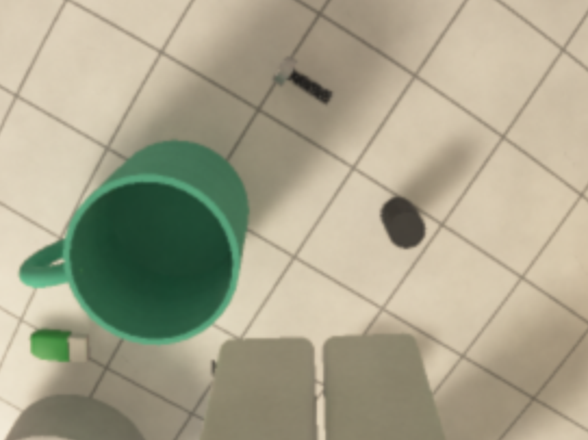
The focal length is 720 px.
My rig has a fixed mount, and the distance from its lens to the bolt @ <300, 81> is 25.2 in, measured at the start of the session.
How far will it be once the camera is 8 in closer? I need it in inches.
17.2
